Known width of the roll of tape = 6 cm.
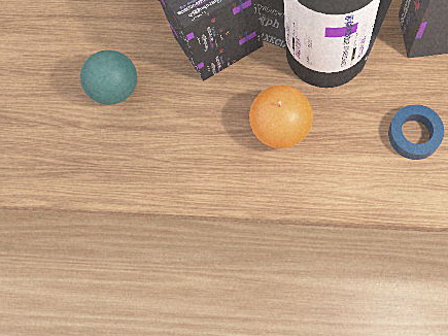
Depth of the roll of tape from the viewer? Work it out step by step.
True size = 6.0 cm (as stated)
Edges: (393, 117), (438, 146)
Size in pixels = √((438 - 393)² + (146 - 117)²) = 54 px
Focal length ≈ 590 px
Distance = focal length · true size / size in pixels = 590 · 6.0 / 54 = 65.6 cm
